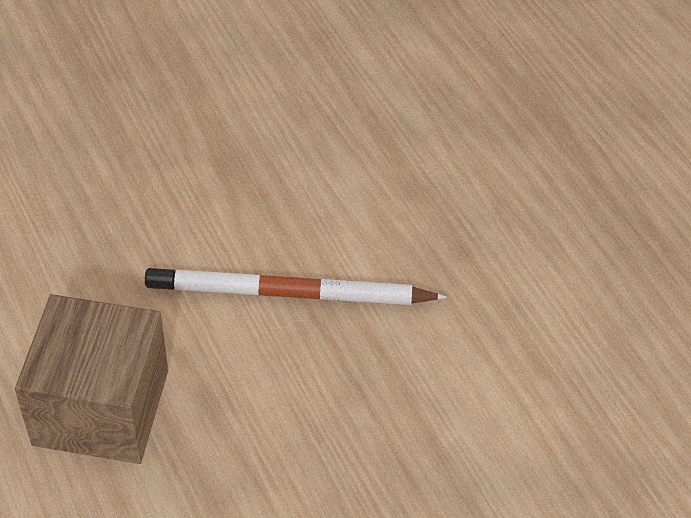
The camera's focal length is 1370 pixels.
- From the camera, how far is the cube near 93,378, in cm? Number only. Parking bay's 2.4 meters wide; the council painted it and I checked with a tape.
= 56.8
